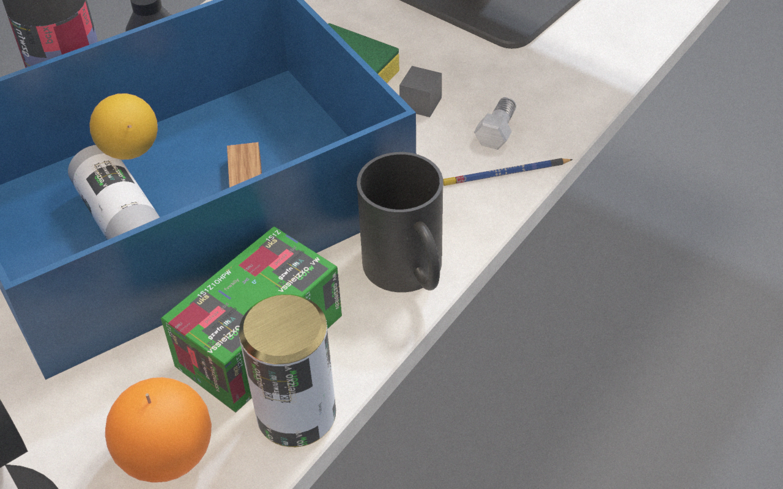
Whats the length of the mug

5in

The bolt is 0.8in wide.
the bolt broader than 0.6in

yes

